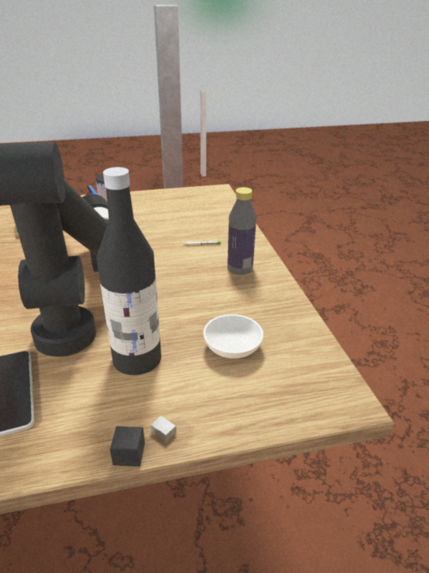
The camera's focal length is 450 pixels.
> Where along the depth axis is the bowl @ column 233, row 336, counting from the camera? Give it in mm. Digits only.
749
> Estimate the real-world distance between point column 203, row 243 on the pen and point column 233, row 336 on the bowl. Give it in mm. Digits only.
323
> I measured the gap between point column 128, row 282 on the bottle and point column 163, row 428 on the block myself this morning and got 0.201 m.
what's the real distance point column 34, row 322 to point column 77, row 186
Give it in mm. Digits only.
3451
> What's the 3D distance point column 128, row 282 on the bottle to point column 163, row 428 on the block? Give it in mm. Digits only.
201
